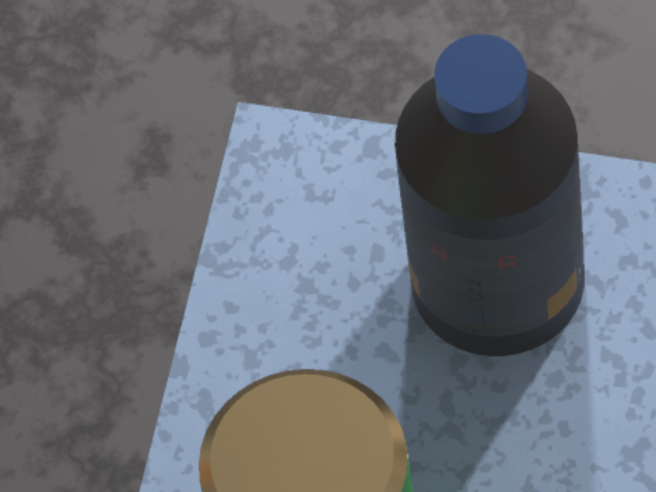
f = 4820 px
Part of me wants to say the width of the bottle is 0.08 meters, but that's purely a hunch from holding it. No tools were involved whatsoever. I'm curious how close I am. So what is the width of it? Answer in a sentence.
For the bottle, the width is 0.06 meters.
